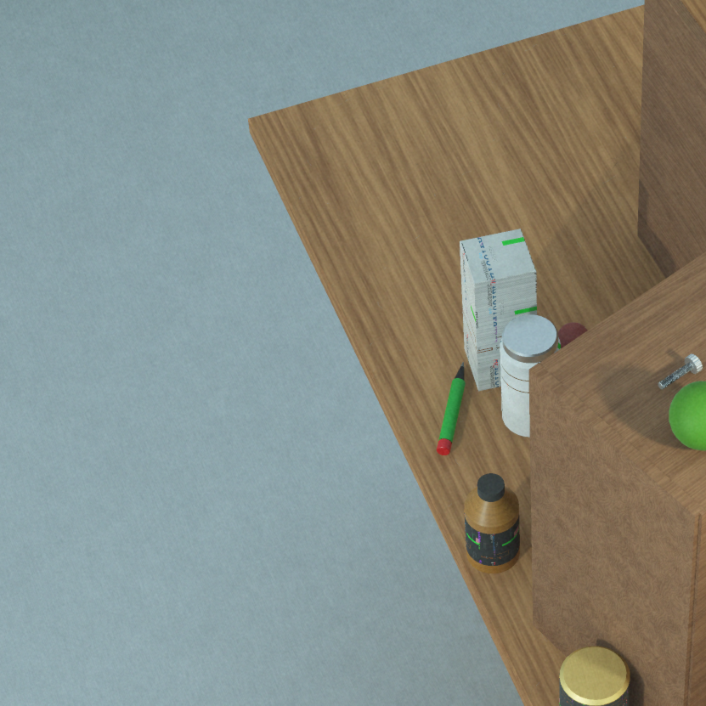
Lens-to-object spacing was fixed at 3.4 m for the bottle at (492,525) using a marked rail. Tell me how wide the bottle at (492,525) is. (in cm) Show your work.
Depth = 340.0 cm (given)
Edges: (464, 524), (518, 522)
Apparent size = sqrt((518 - 464)^2 + (524 - 522)^2) = 54 px
Focal length: about 2660 px
Actual size = depth * apparent size / focal length = 340.0 * 54 / 2660 = 6.9 cm
